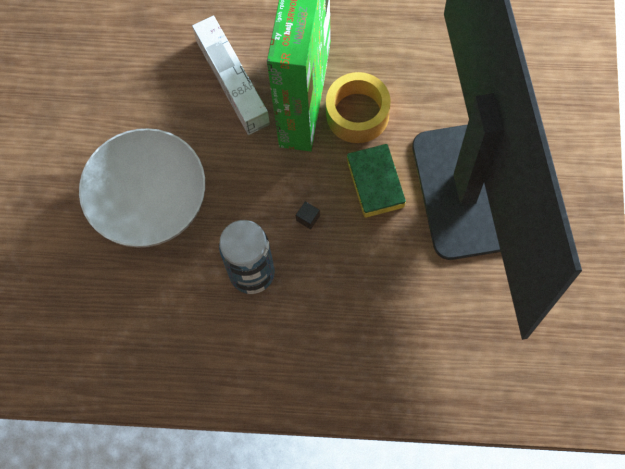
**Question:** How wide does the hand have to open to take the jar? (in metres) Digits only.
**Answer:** 0.07

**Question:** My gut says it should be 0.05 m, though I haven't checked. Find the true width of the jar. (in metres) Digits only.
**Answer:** 0.07

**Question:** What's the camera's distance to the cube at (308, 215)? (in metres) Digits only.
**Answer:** 1.52

